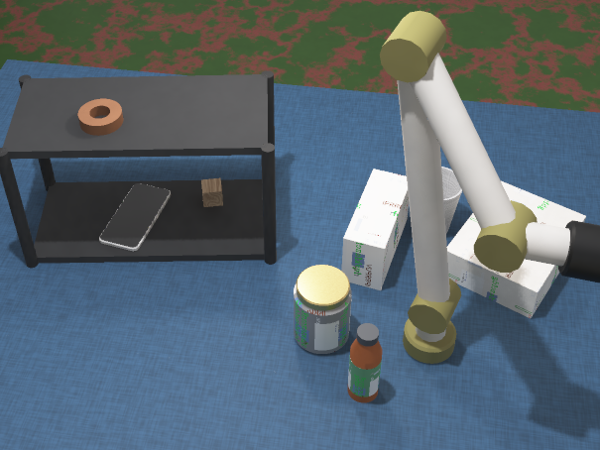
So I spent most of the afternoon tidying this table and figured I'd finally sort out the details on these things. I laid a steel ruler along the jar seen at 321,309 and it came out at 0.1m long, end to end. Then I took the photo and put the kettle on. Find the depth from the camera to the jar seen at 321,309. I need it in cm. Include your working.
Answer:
Physical size = 10.0 cm (your figure)
Opposite edges: (322, 265), (322, 353)
Size in pixels = 353 - 265 = 88 px
Focal length ≈ 920 px
Depth = focal length · physical size / size in pixels = 920 · 10.0 / 88 = 104.5 cm
